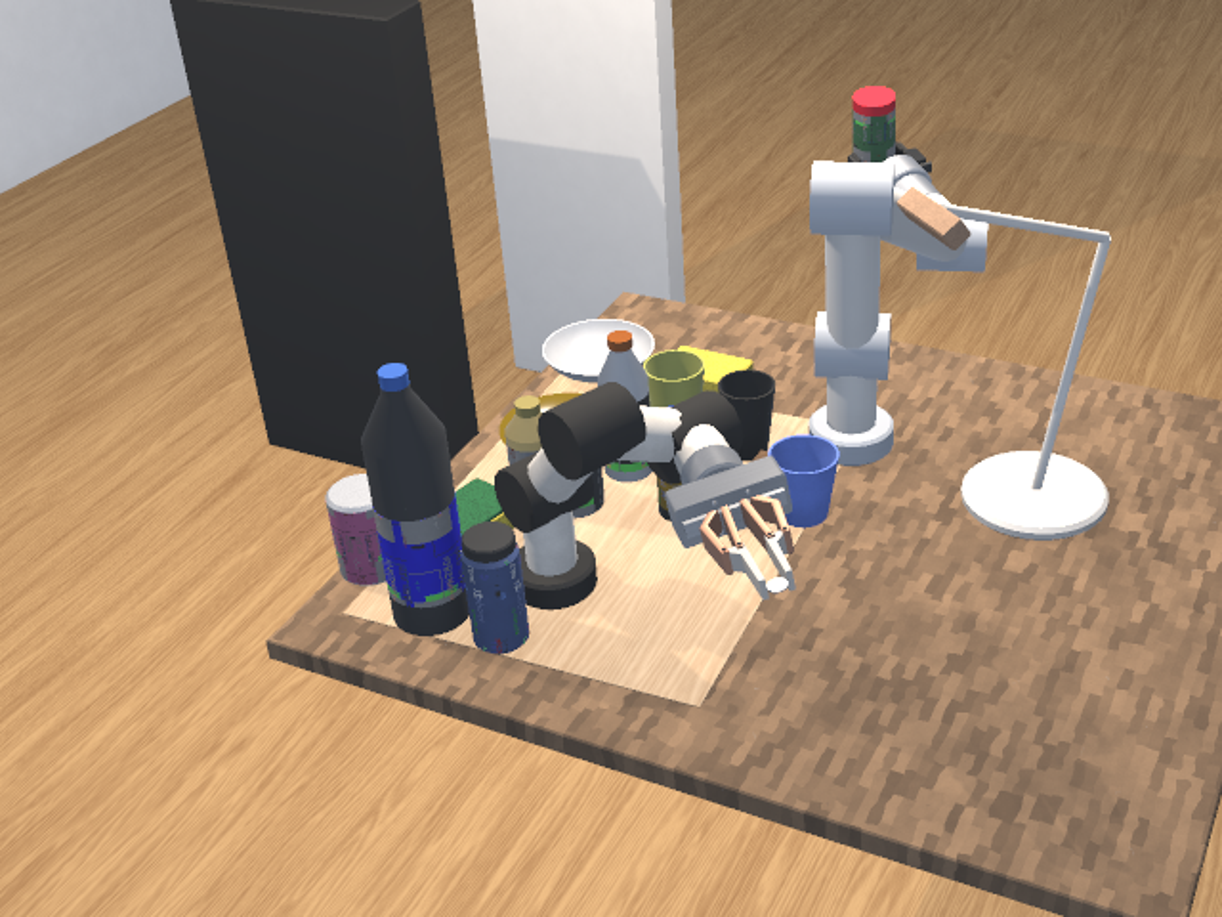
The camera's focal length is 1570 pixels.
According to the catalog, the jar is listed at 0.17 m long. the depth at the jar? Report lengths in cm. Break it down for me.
True span = 17.0 cm, as given
Endpoints: (485, 522), (504, 652)
Apparent span = √((504 − 485)² + (652 − 522)²) = 131 px
Distance = focal length × true span / apparent span = 1570 × 17.0 / 131 = 203.7 cm
